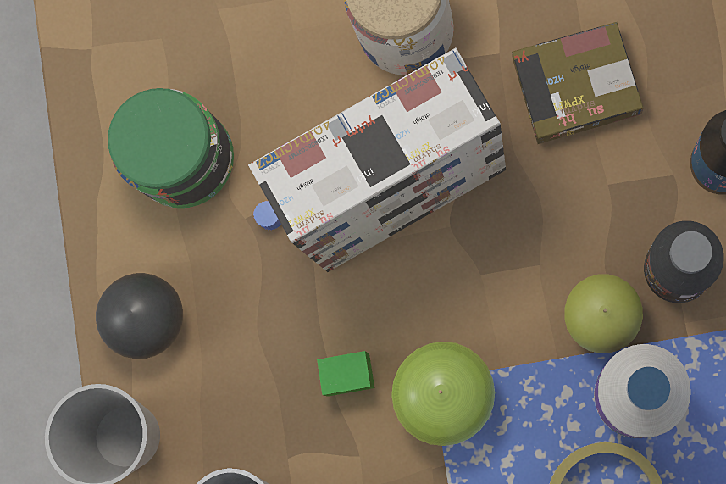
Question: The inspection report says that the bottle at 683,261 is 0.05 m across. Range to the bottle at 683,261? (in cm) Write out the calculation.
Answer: True size = 5.0 cm (as stated)
Edges: (657, 235), (708, 287)
Size in the image = √((708 - 657)² + (287 - 235)²) = 73 px
Focal length ≈ 1730 px
Distance = focal length × true size / size in the image = 1730 × 5.0 / 73 = 118.5 cm
